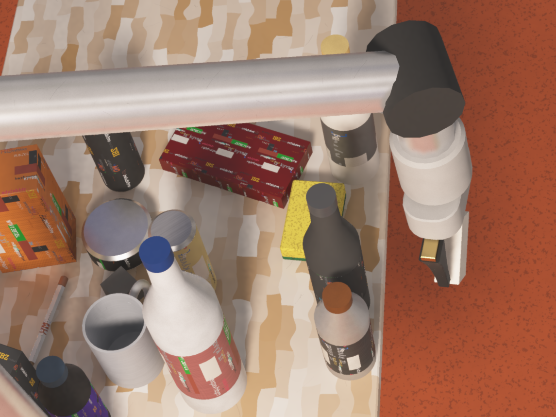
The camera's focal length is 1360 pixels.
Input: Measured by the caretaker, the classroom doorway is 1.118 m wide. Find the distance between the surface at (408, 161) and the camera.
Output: approximately 1 m
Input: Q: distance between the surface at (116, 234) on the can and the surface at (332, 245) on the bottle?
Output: approximately 0.316 m
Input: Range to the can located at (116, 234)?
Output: approximately 1.584 m
